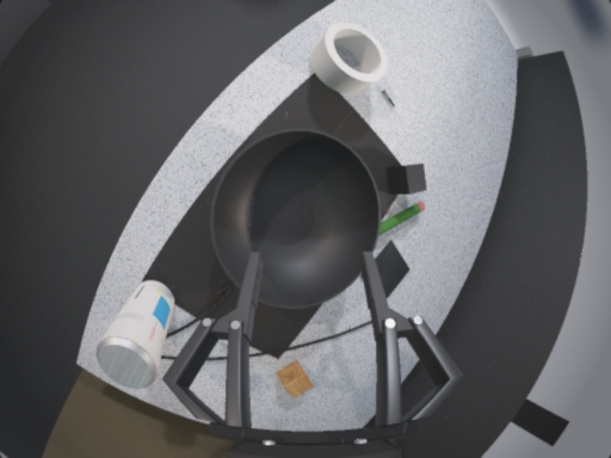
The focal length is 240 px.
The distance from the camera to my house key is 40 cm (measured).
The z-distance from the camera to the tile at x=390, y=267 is 37 cm.
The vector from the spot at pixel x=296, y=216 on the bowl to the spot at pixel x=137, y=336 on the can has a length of 22 cm.
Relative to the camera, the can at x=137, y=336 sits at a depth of 13 cm.
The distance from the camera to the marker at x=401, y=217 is 34 cm.
